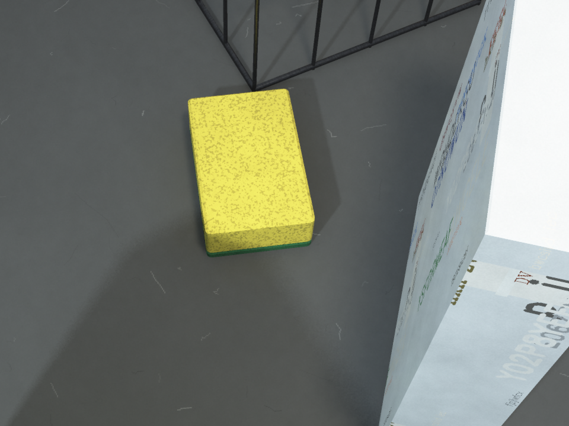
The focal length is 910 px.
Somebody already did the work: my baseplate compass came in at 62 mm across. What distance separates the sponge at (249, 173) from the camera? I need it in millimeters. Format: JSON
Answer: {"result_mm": 623}
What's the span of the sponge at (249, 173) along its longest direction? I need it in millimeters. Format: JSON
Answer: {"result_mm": 118}
